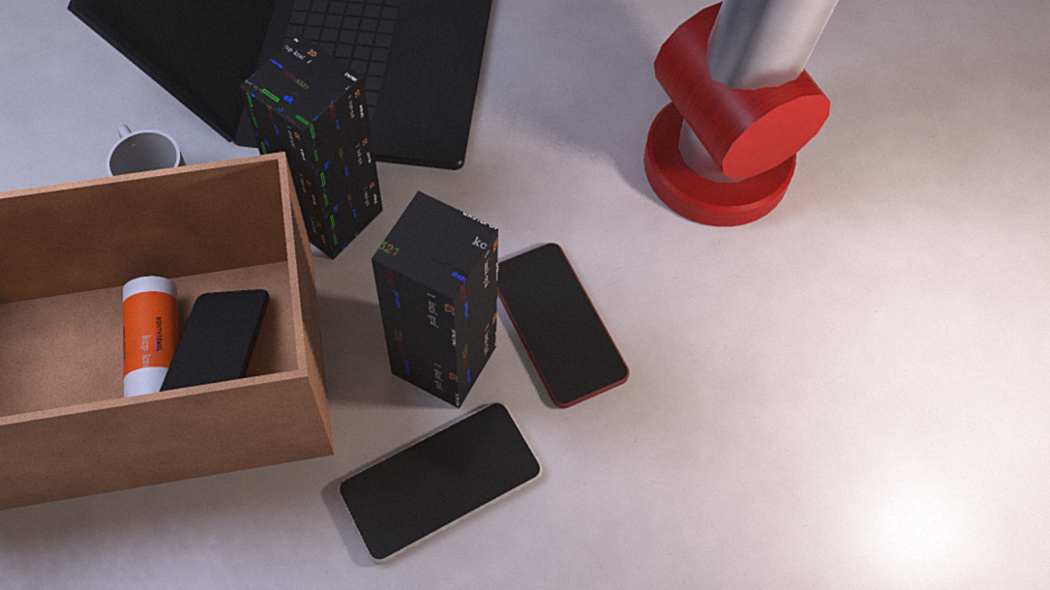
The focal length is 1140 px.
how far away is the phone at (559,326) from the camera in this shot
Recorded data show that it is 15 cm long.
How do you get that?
Actual size = 15.0 cm (from the question)
Edge pixels: (522, 252), (595, 394)
Size in pixels = sqrt((595 - 522)^2 + (394 - 252)^2) = 160 px
Distance = focal length * actual size / size in pixels = 1140 * 15.0 / 160 = 106.9 cm
